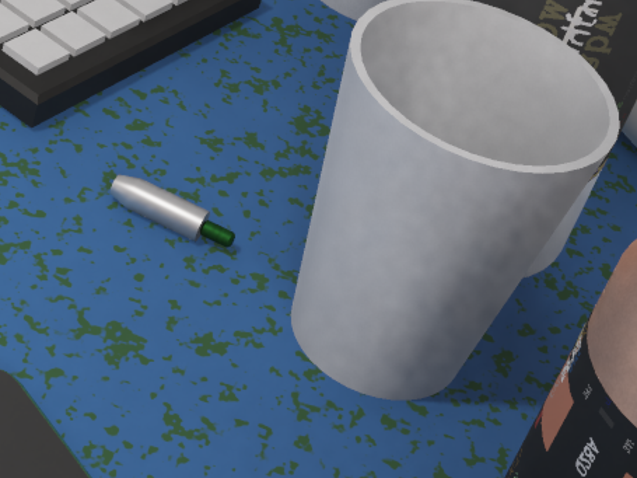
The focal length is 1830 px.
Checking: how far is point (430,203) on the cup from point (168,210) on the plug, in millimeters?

My estimate is 115 mm.

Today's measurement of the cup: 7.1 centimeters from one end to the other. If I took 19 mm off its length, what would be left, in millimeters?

It works out to 52 mm.

